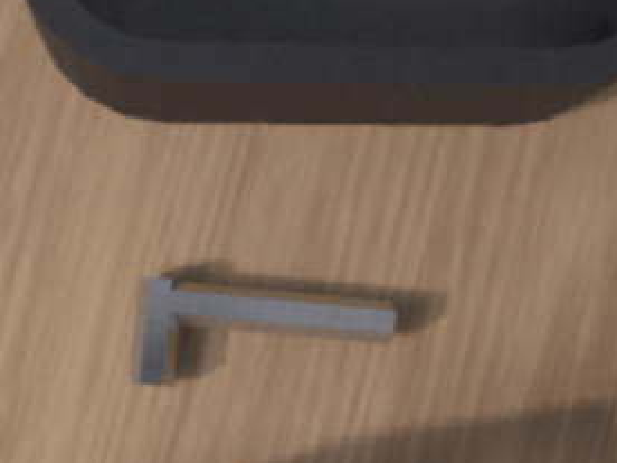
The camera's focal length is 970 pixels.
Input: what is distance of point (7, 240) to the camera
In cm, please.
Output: 19 cm
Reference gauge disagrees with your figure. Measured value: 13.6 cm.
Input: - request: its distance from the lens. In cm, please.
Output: 13.6 cm
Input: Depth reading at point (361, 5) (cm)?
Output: 14.6 cm
